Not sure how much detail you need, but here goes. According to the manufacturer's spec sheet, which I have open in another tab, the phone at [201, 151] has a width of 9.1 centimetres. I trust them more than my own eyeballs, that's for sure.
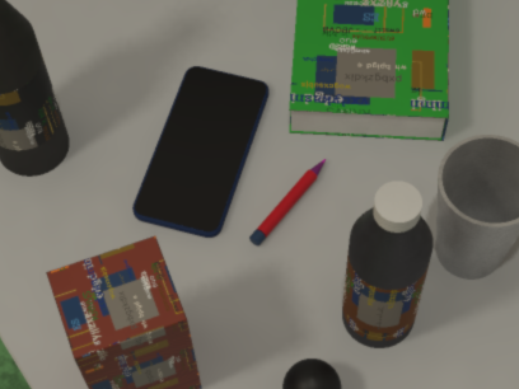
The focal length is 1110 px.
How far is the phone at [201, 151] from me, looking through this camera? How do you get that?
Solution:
Real span = 9.1 cm (from the question)
Edges: (161, 136), (244, 165)
Span in pixels = sqrt((244 - 161)^2 + (165 - 136)^2) = 88 px
Distance = focal length * real span / span in pixels = 1110 * 9.1 / 88 = 114.8 cm
